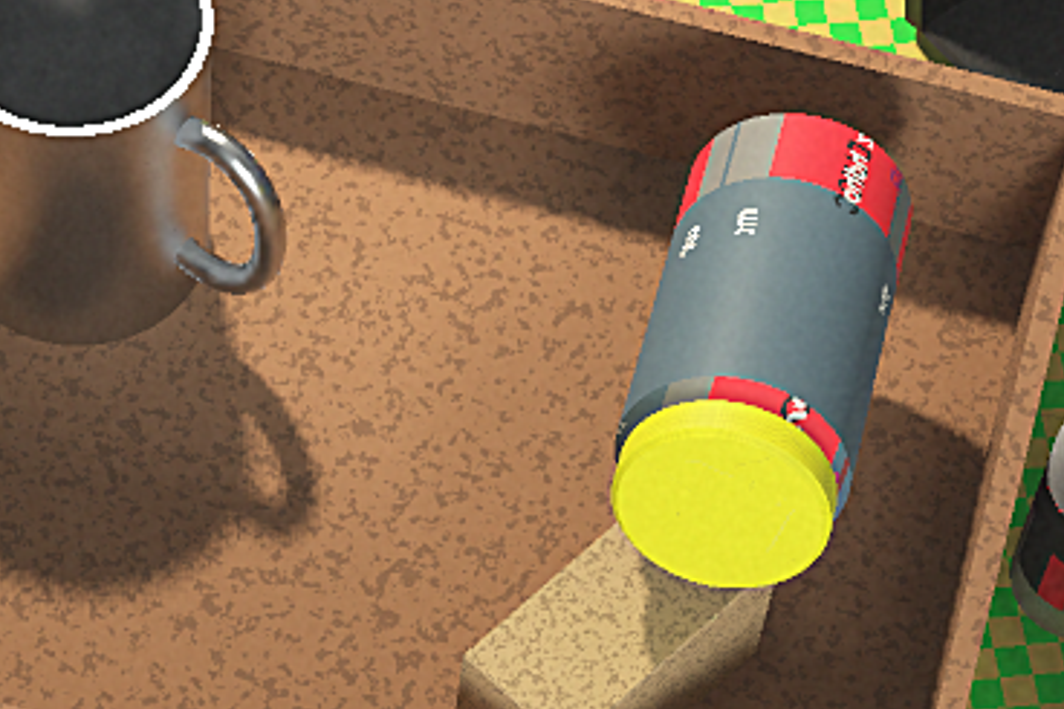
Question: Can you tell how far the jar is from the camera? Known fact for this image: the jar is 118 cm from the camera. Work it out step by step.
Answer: Depth: about 118.0 cm (given)
No estimate is needed, so the answer is 118.0 cm.
